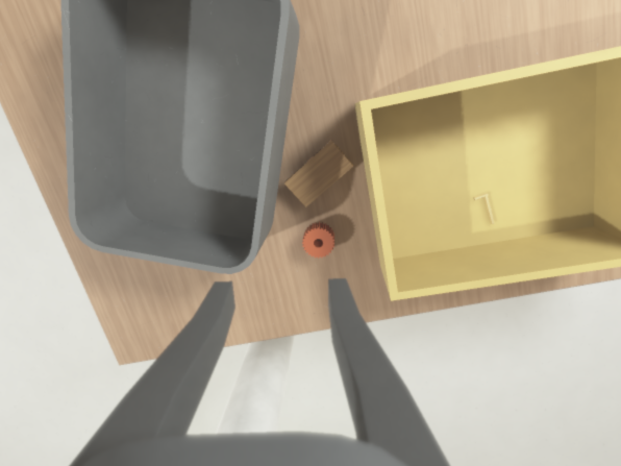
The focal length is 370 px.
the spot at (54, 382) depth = 1.33 meters
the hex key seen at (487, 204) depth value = 0.35 meters
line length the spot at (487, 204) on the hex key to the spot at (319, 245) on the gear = 0.17 meters
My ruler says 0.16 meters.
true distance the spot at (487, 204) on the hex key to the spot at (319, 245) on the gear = 0.16 meters
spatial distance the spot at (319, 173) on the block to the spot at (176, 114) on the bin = 0.14 meters
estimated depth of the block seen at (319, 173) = 0.33 meters
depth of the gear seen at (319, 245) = 0.35 meters
